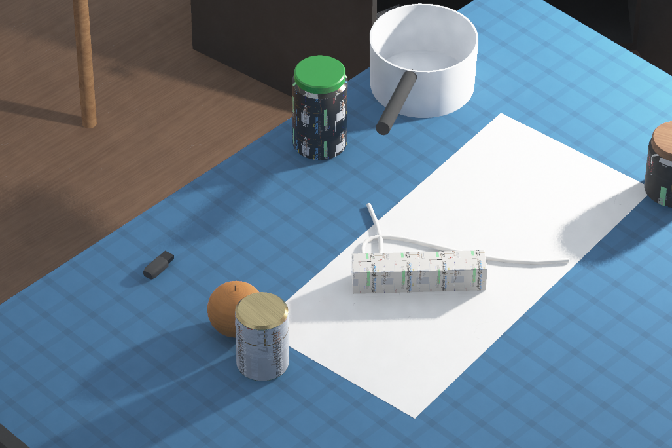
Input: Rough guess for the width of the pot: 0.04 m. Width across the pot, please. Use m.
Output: It's about 0.16 m across.
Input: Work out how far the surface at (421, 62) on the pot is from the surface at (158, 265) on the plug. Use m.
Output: About 0.62 m, straight-line.
